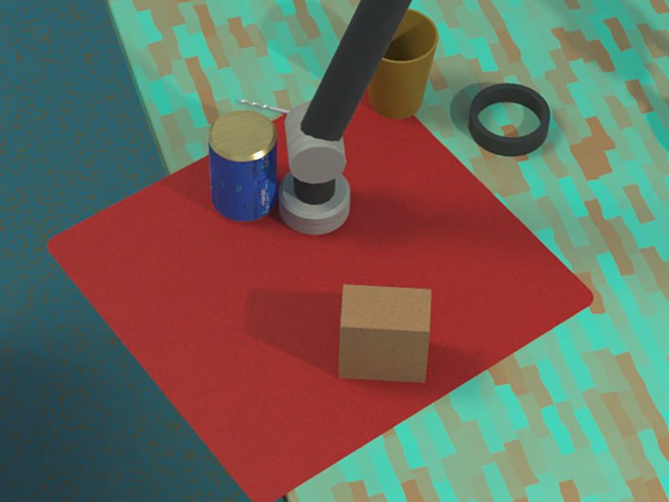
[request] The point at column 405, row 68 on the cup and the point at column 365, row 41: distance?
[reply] My estimate is 0.24 meters.
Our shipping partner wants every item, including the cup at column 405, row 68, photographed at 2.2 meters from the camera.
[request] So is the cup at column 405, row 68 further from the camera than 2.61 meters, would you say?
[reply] No.
